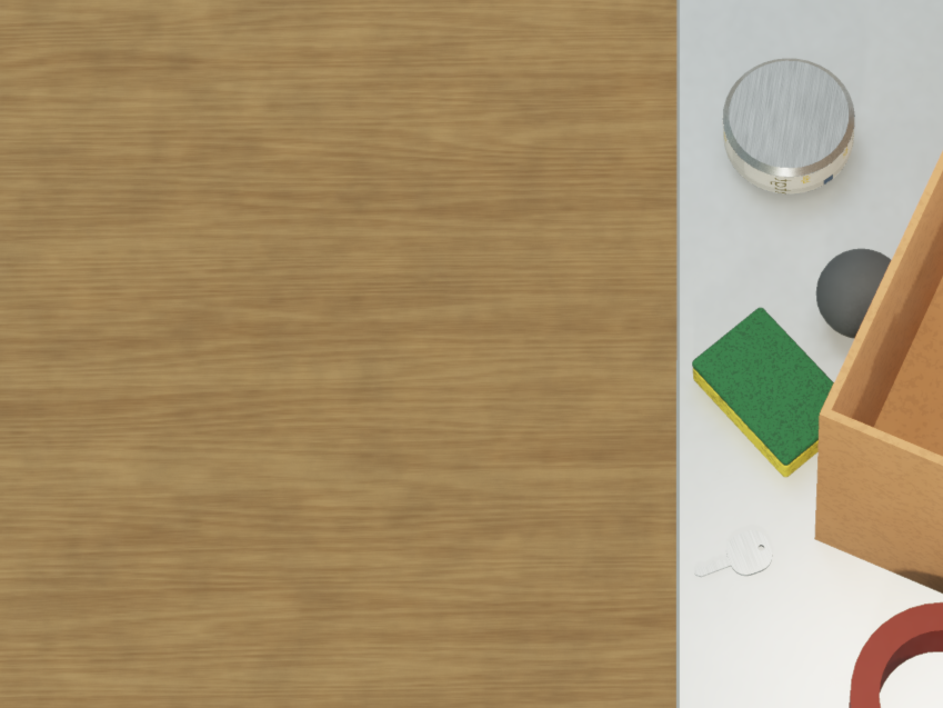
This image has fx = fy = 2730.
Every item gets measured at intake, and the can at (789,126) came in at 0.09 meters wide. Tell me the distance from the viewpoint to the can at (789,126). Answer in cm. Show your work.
True size = 9.0 cm (from the question)
Edge pixels: (723, 126), (853, 126)
Size in the image = 853 - 723 = 130 px
Distance from the camera = focal length * true size / size in the image = 2730 * 9.0 / 130 = 189.0 cm
